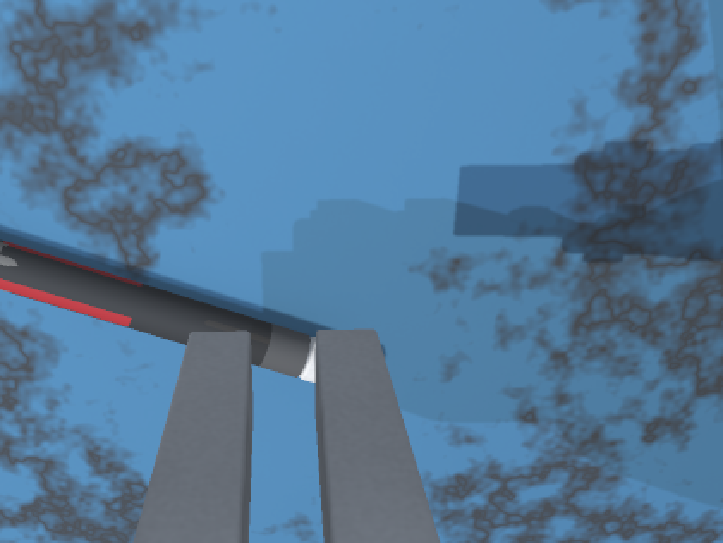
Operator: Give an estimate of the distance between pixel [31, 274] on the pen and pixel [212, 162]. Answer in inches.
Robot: 1.3
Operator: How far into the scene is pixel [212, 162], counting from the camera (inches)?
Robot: 5.2
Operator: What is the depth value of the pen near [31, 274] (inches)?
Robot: 5.1
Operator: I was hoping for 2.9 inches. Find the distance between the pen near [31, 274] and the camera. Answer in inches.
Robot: 5.1
